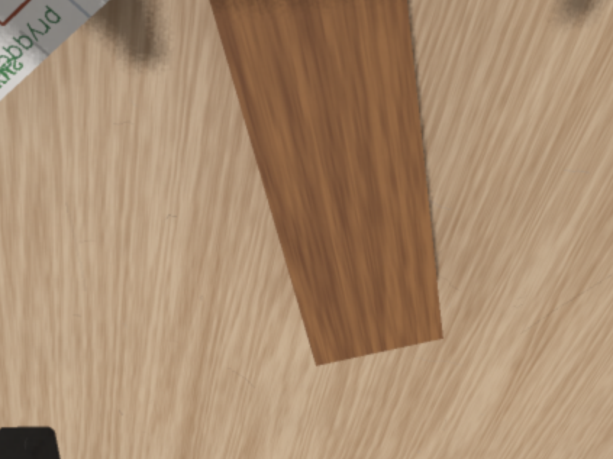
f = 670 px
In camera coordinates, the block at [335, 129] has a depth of 14.3 centimetres.
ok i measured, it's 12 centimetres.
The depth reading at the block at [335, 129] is 12 centimetres.
